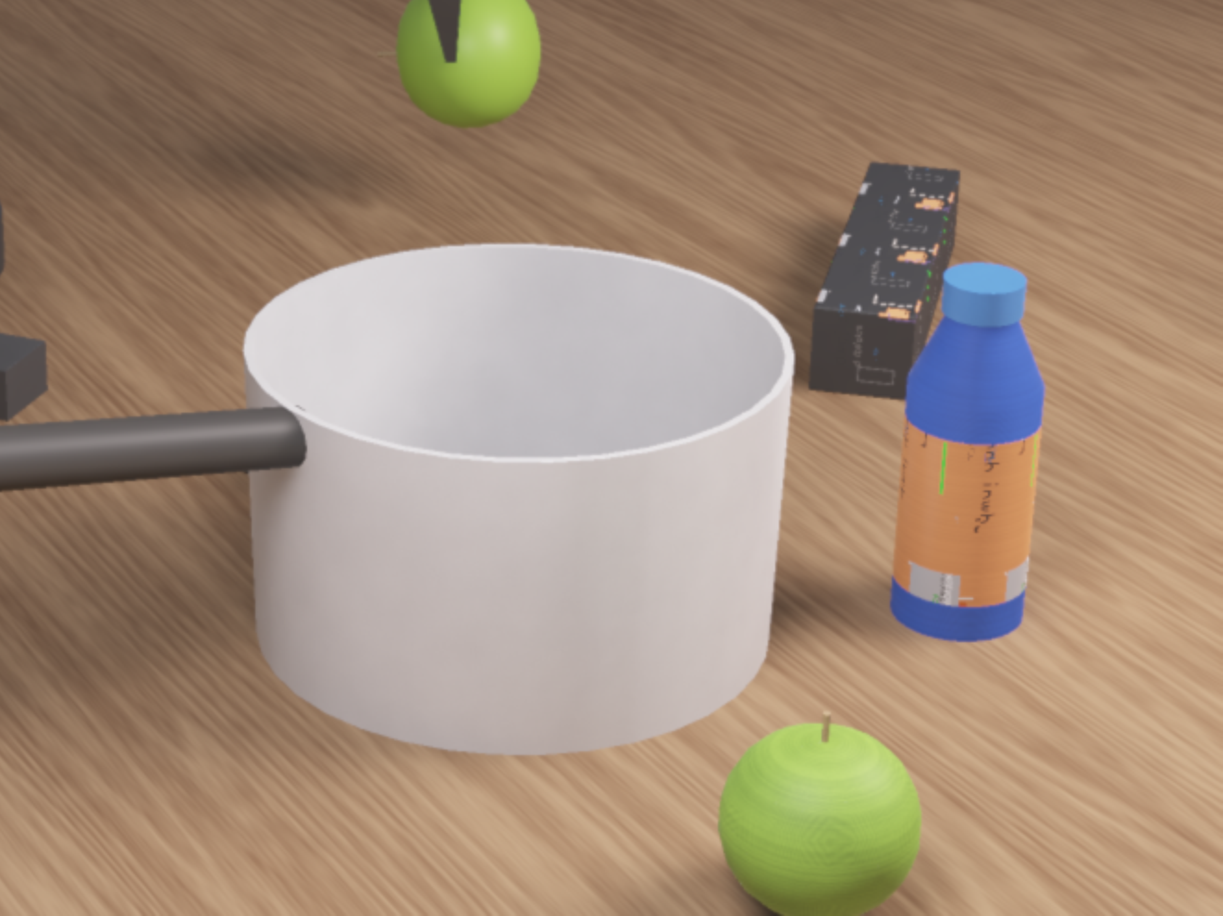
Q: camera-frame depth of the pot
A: Roughly 1052 mm from the viewpoint.
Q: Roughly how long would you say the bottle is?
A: I make the bottle about 143 mm.
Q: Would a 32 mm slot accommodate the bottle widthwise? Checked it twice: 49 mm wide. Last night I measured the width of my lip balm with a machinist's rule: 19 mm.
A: no
